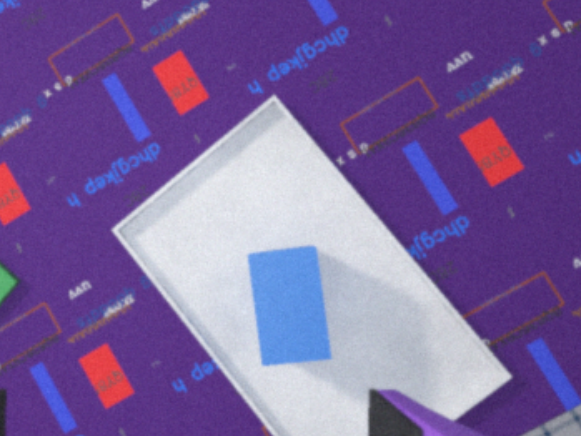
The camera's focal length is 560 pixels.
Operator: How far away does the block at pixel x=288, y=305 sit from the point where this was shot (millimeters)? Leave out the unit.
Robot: 362
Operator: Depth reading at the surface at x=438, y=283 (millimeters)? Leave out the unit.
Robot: 439
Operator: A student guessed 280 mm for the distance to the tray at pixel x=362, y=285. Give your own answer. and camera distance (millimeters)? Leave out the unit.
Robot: 434
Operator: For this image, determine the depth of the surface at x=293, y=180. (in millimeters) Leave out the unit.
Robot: 435
